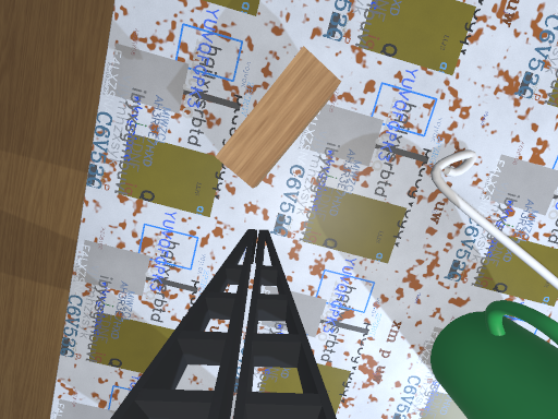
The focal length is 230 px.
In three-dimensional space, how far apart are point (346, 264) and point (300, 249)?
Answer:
1.6 inches
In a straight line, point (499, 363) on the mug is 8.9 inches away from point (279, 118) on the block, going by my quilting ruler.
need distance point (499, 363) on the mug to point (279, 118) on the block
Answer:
8.9 inches
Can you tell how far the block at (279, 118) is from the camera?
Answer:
5.7 inches
